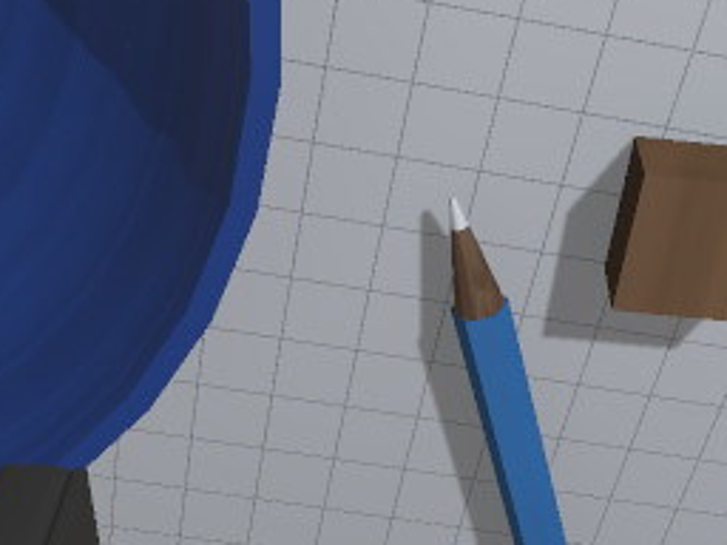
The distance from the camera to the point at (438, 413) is 7.8 inches.
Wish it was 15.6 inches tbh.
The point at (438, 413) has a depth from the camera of 7.8 inches.
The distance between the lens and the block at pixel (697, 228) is 6.4 inches.
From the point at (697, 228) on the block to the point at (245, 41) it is 2.8 inches.
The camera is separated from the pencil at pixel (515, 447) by 7.5 inches.
